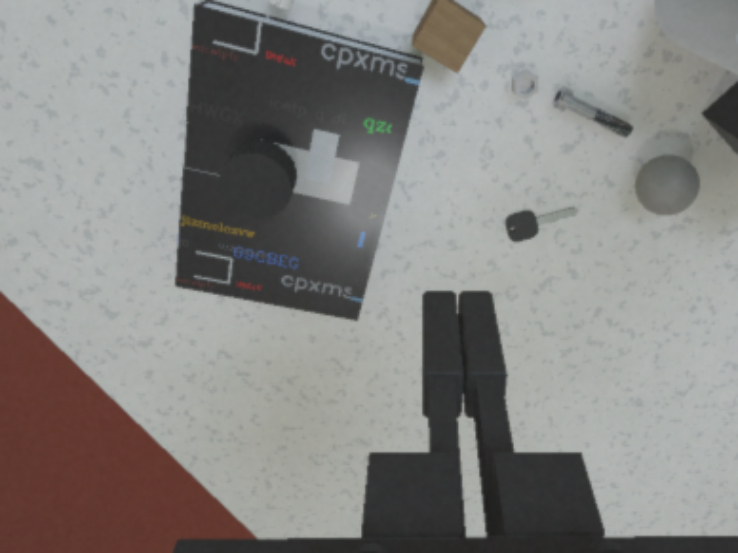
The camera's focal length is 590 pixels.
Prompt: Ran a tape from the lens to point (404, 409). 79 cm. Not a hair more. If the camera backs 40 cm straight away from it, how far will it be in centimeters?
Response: 119

